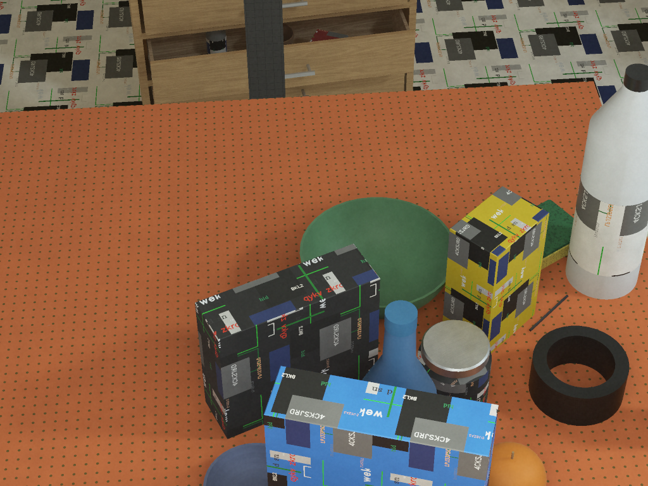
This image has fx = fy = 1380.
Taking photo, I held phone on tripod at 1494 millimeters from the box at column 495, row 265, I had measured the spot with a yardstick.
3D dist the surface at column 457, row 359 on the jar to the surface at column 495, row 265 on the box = 112 millimeters
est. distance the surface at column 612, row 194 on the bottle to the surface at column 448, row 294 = 218 millimeters
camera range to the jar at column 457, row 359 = 1471 millimeters
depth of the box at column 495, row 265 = 1494 millimeters
